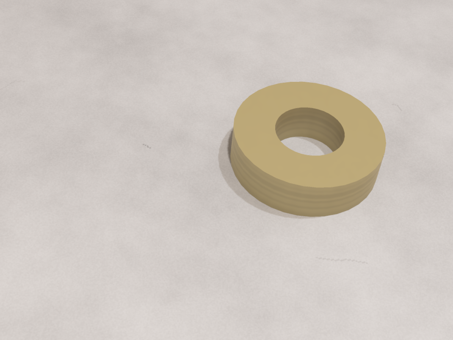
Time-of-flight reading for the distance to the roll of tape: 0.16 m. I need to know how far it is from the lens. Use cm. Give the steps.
Depth ≈ 16.0 cm, as given
So the depth is 16.0 cm.
